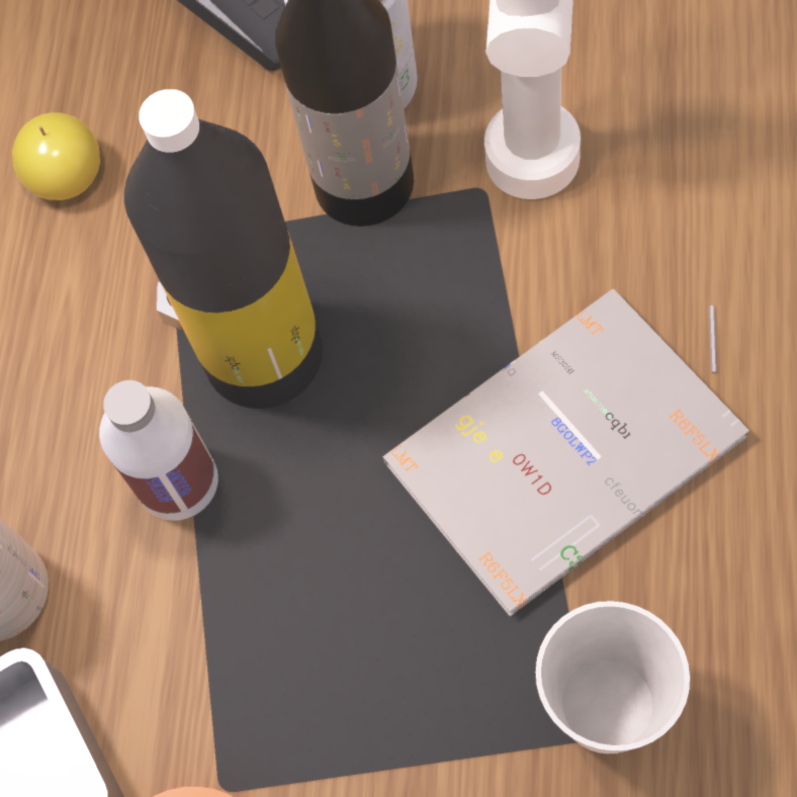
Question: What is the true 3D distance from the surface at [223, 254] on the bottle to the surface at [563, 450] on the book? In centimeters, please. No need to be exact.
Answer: 29

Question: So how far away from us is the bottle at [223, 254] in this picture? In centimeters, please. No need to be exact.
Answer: 89

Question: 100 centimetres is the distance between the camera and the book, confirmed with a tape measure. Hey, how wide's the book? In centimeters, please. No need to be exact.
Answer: 14

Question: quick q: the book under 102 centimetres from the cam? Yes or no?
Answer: yes

